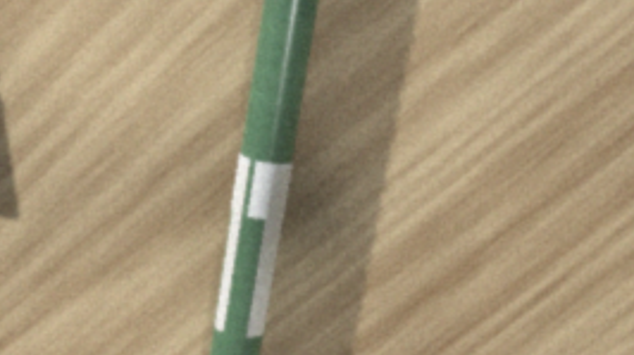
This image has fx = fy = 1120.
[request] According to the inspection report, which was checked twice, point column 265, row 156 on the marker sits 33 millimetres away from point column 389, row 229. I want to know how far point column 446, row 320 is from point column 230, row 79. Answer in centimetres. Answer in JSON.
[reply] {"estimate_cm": 6.8}
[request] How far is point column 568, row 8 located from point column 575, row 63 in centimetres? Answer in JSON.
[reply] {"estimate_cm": 1.1}
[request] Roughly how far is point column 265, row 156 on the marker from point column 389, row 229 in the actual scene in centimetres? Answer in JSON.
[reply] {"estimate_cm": 3.3}
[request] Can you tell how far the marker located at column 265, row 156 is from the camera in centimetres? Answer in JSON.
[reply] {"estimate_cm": 21.4}
